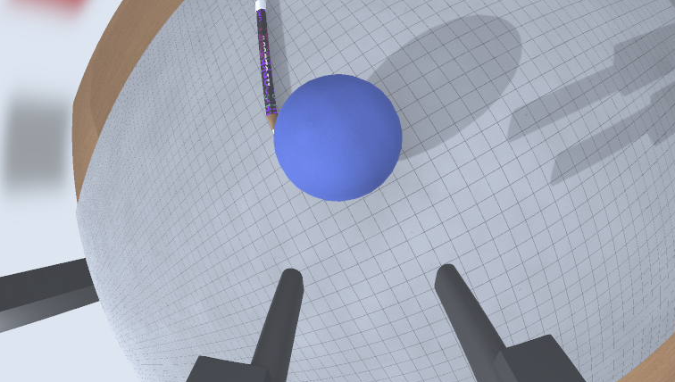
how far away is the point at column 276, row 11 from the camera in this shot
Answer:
17.3 centimeters
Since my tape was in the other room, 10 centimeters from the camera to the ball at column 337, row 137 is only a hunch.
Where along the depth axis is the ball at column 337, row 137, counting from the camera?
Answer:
9.4 centimeters
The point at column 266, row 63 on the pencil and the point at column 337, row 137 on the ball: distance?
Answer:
11.5 centimeters
